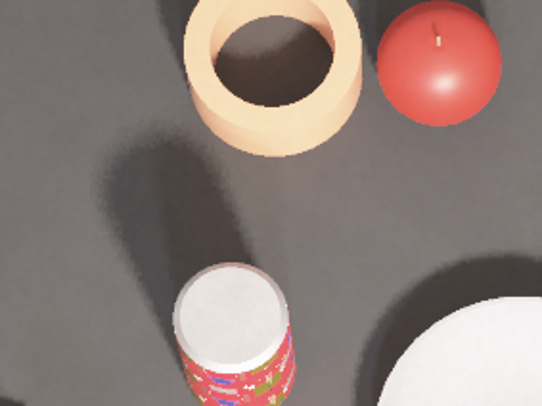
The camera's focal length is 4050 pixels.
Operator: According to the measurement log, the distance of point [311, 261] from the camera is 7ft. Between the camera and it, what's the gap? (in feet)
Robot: 7ft
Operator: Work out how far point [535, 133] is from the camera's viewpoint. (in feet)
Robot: 7ft
